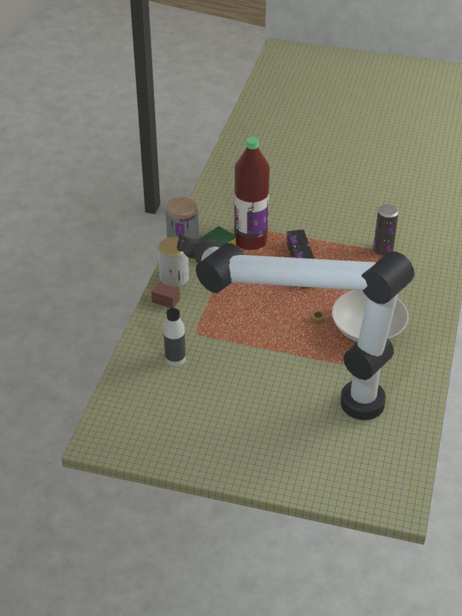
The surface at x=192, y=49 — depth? about 5.07 metres
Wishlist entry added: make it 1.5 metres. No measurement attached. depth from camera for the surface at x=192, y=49 about 5.07 metres
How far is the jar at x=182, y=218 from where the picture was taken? about 2.62 metres
